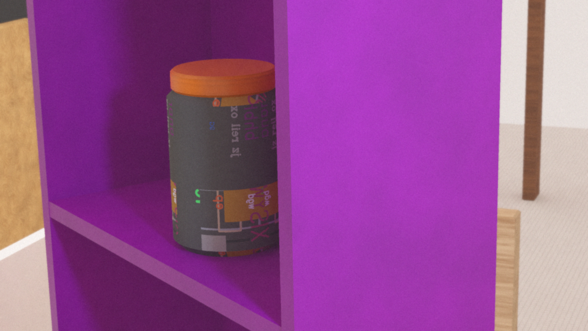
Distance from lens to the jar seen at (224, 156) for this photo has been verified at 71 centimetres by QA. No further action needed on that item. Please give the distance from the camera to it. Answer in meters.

No need to estimate: it's 0.71 meters.

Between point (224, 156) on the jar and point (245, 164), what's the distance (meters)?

Straight line: 0.014 meters.

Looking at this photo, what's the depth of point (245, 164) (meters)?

0.714 meters from the camera.

